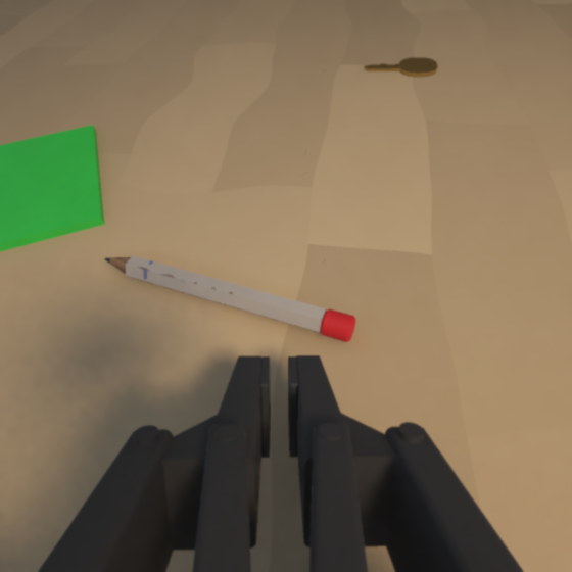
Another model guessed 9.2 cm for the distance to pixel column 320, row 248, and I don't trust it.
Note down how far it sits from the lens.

18.4 cm

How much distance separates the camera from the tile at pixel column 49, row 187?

22.1 cm

